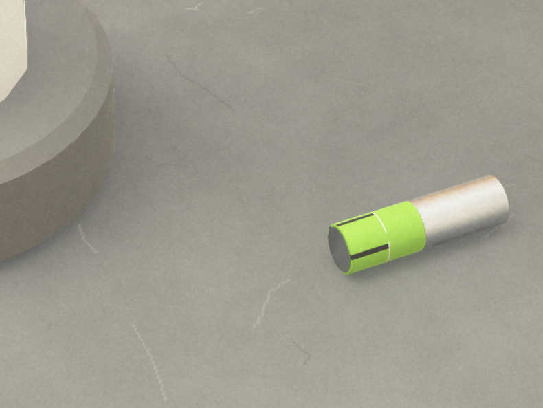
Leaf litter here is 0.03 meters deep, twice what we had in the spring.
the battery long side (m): 0.052
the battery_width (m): 0.014
